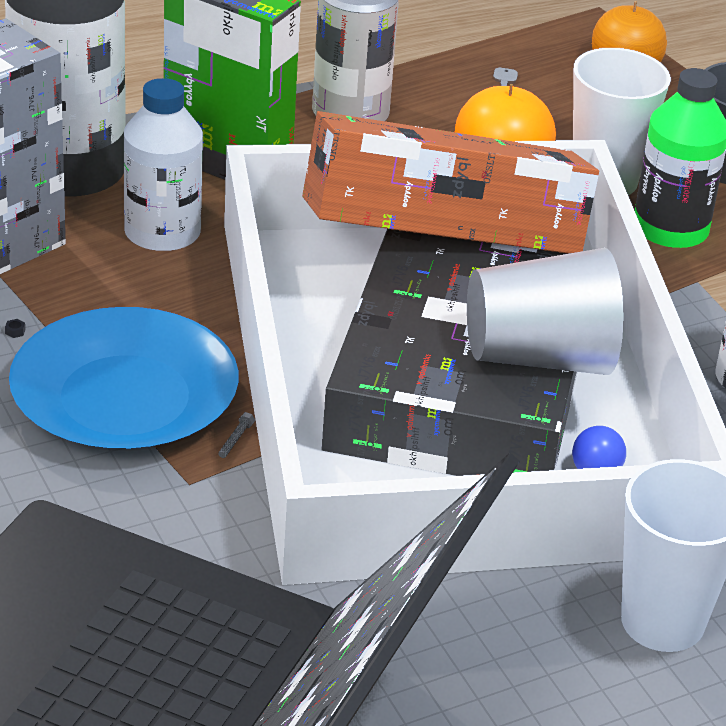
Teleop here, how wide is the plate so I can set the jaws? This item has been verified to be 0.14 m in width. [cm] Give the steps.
Real span = 14.0 cm (from the question)
So the width is 14.0 cm.
